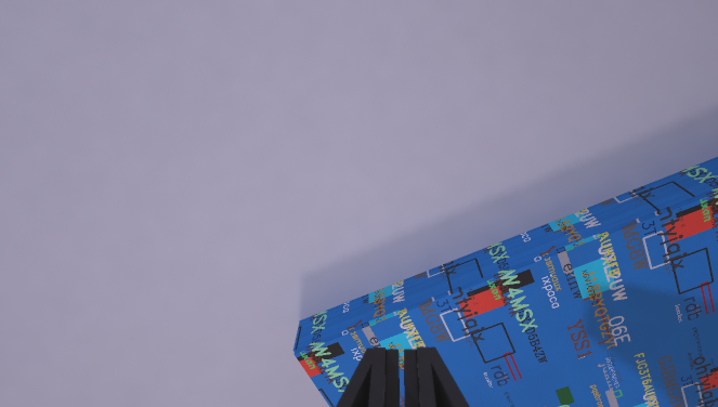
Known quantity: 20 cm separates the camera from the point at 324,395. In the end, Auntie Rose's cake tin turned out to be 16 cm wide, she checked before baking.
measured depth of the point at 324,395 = 20 cm
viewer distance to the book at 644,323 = 18 cm
